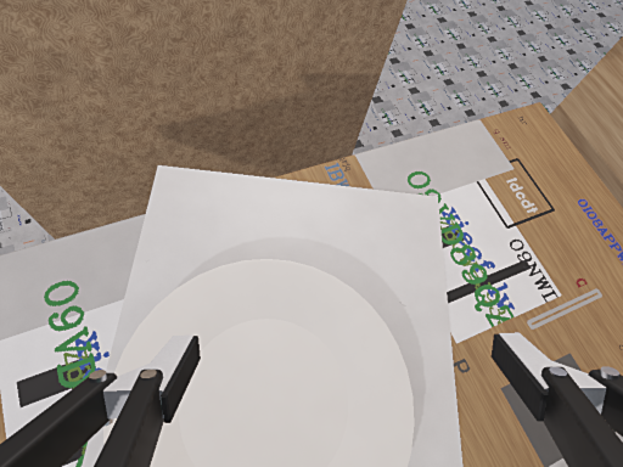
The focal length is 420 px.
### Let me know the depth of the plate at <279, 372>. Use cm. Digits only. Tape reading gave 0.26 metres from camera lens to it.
26

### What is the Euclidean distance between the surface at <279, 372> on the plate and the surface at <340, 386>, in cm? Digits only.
3.9

